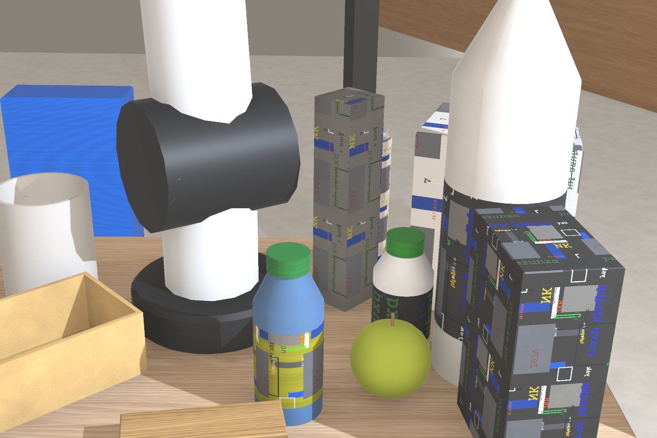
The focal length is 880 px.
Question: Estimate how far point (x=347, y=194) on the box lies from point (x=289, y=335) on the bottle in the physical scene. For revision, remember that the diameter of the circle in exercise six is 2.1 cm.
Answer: About 17.3 cm.

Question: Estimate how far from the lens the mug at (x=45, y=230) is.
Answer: About 69.7 cm.

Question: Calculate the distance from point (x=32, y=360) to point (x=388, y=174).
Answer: About 36.6 cm.

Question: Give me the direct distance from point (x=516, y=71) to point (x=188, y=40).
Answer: About 23.7 cm.

